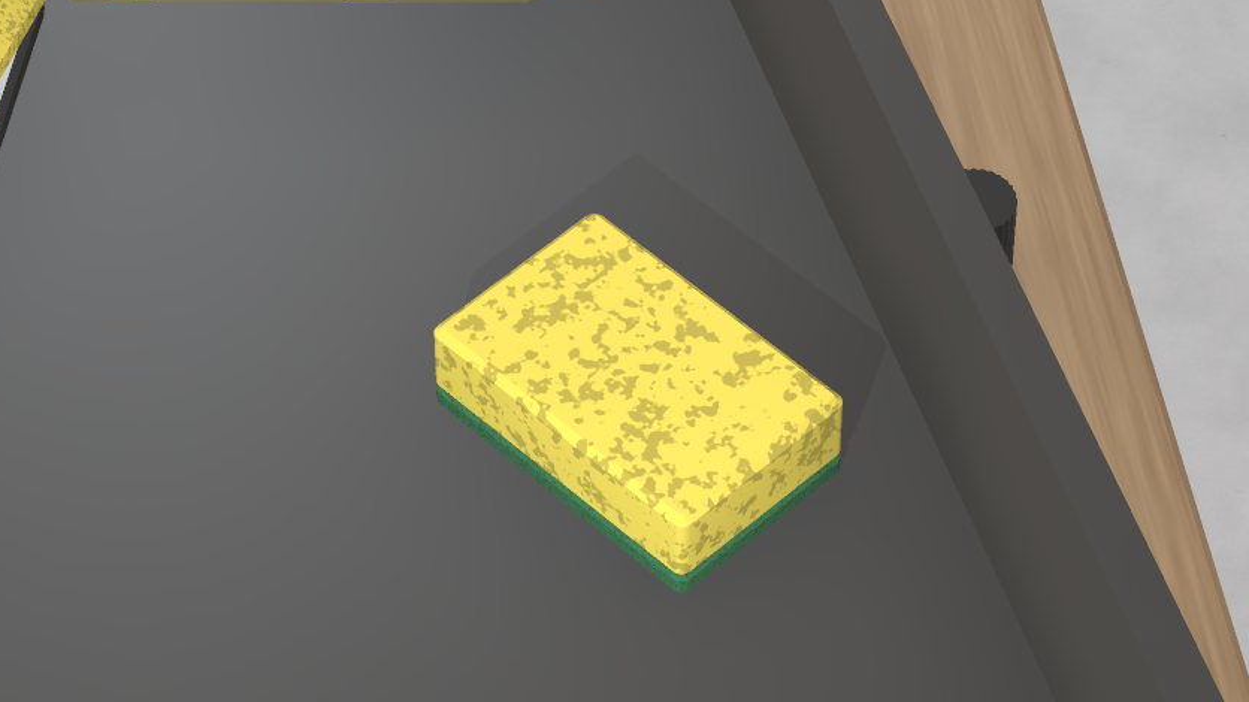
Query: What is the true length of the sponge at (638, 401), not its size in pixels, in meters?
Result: Approx. 0.09 meters.
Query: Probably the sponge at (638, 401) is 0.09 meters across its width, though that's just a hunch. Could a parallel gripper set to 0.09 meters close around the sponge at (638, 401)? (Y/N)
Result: Y.
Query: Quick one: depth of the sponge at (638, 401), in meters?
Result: Approx. 1.33 meters.
